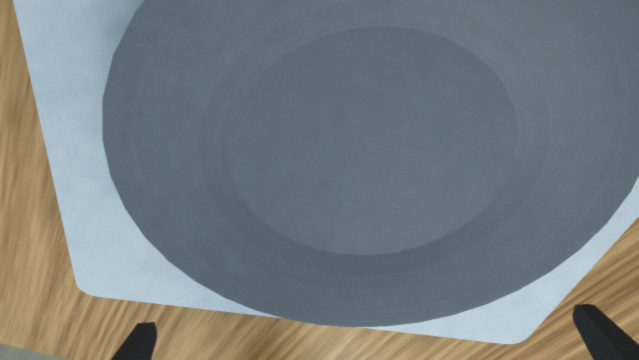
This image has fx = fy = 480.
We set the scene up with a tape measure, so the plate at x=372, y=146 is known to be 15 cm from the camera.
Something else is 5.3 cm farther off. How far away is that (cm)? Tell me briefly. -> That comes to 20.3 cm.
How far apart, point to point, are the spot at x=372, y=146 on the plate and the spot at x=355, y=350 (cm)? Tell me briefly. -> It comes to 13 cm.
